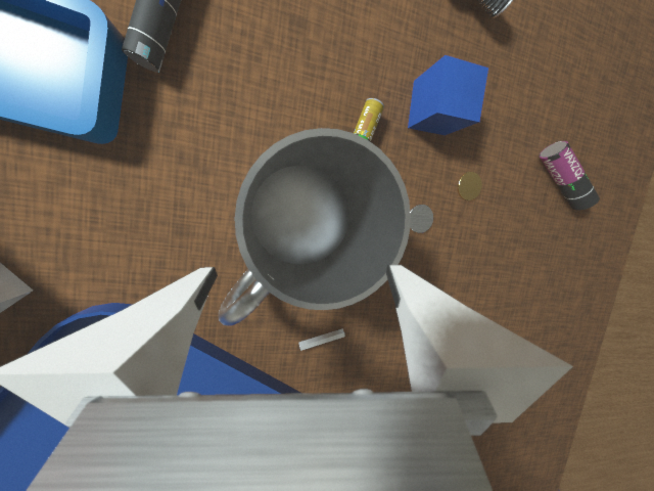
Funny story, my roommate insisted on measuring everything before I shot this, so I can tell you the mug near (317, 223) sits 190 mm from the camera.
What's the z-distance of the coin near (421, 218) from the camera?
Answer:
That's 214 mm.
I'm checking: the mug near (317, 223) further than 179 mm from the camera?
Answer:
yes
